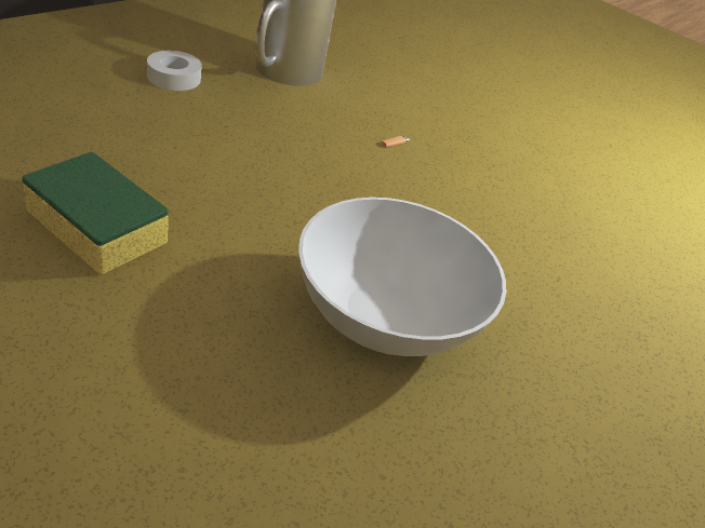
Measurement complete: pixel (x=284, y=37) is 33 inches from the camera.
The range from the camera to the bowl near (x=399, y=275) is 24.6 inches.
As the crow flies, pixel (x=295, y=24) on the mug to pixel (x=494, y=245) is 14.5 inches.
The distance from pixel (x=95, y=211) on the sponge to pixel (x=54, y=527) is 10.3 inches.
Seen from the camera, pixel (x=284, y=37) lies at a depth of 33 inches.
